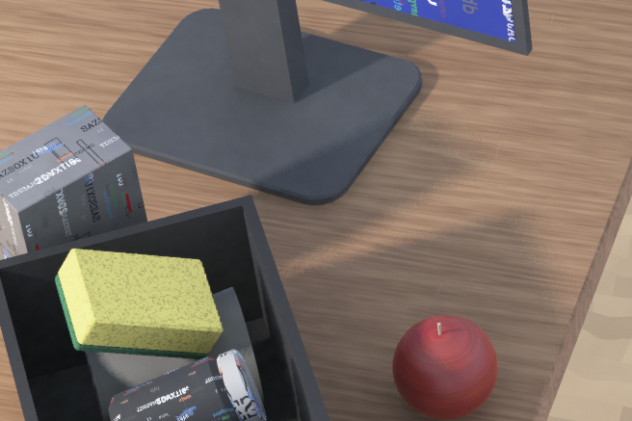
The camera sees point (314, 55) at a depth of 9.6 ft.
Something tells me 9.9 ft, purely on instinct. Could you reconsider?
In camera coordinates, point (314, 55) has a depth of 9.6 ft.
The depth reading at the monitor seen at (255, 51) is 9.4 ft.
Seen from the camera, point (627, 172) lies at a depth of 9.2 ft.
